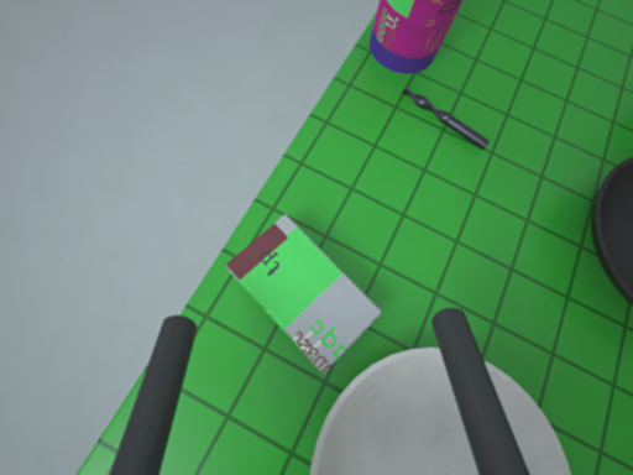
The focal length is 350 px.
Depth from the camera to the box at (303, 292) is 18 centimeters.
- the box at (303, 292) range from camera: 18 centimeters
